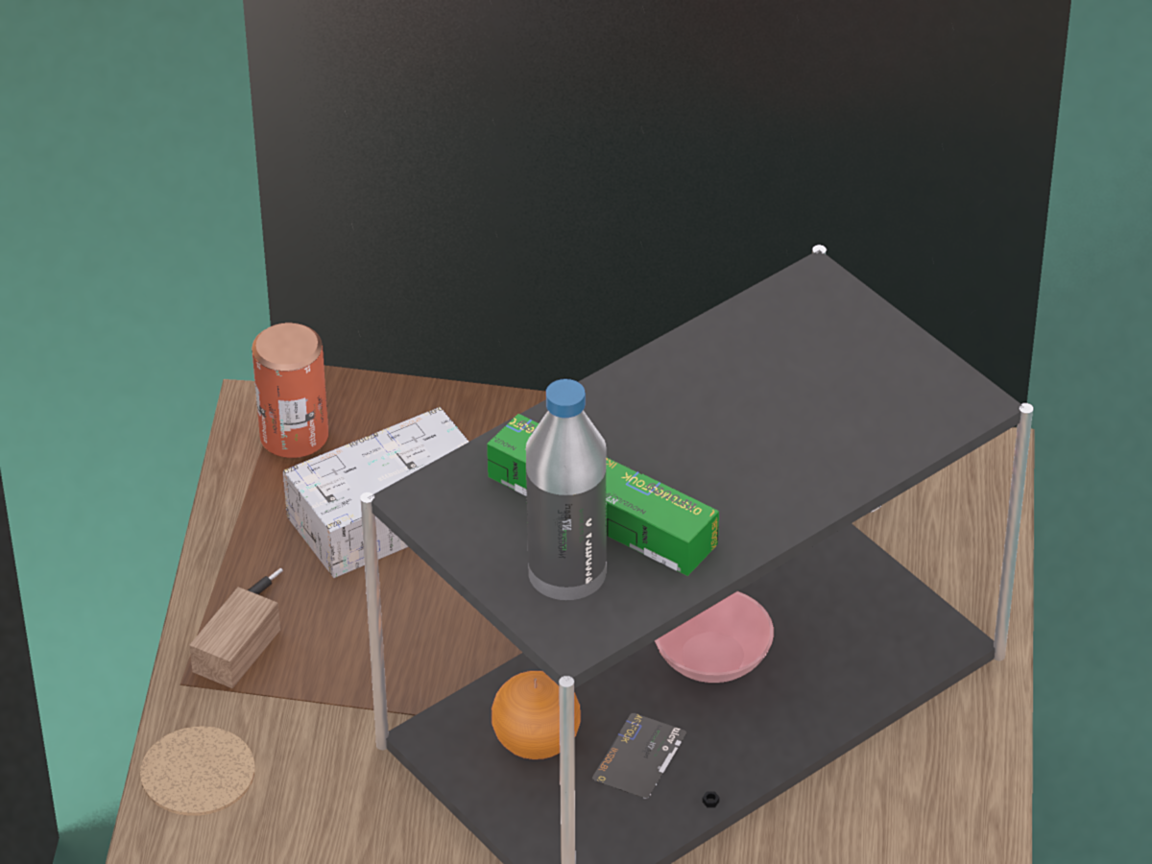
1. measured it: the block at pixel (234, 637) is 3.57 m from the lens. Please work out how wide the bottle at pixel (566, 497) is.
0.07 m
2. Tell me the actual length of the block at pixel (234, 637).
0.1 m
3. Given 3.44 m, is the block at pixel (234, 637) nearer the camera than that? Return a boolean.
false
